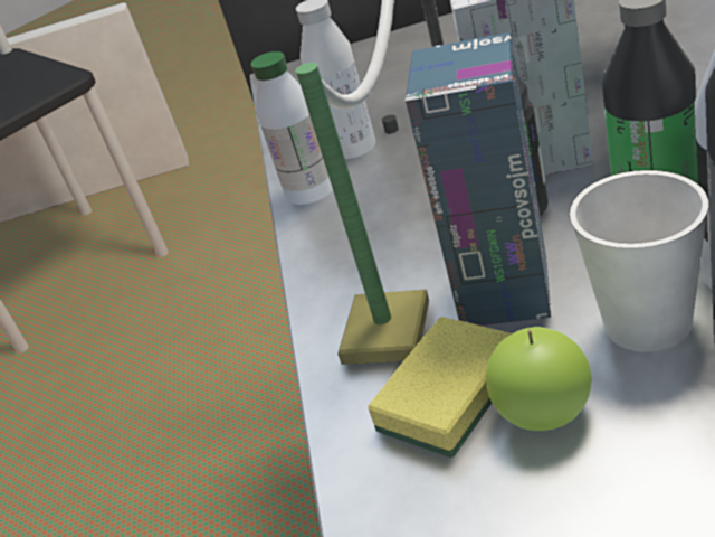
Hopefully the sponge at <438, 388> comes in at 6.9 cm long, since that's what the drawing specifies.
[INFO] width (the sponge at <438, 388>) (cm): 6.6
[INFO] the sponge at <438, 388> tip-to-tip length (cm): 9.9
